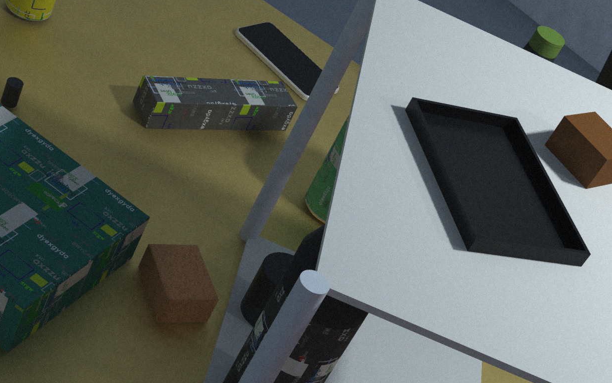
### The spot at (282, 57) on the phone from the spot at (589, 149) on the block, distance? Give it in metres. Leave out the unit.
0.65

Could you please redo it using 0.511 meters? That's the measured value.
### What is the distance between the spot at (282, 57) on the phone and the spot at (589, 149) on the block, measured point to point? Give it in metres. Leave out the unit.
0.511

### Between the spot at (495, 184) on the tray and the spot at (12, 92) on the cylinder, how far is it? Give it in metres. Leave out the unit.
0.447

